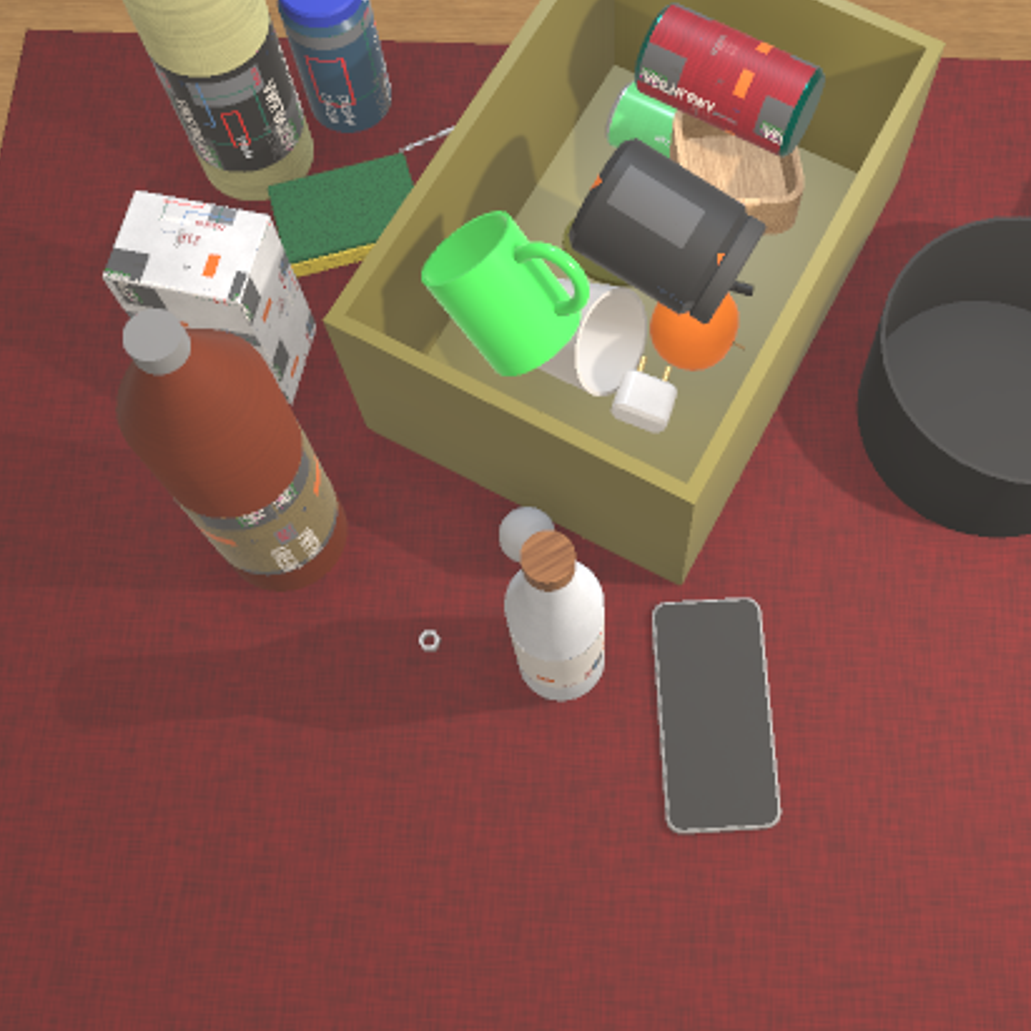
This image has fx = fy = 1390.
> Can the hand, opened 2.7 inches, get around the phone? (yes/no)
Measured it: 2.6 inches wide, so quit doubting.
Yes.
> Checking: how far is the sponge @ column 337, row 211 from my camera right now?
37.5 inches.
